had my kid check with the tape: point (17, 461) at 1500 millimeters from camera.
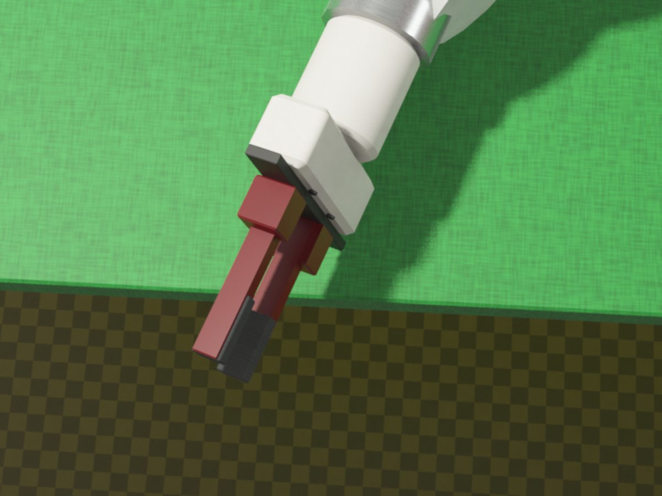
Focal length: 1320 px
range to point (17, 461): 1500 millimeters
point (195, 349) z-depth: 588 millimeters
